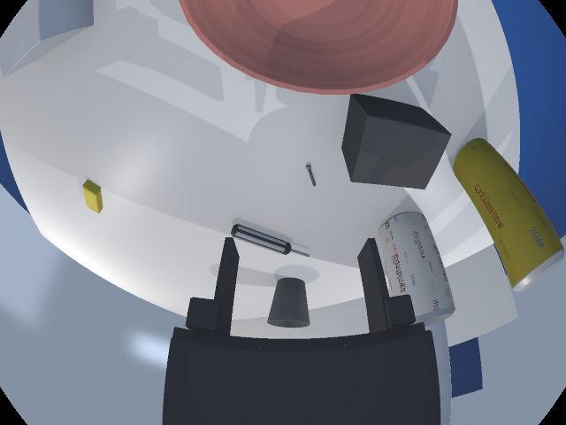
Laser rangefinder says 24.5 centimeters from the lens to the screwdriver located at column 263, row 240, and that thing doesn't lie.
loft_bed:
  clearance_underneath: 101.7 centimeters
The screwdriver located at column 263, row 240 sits 24.5 centimeters from the camera.
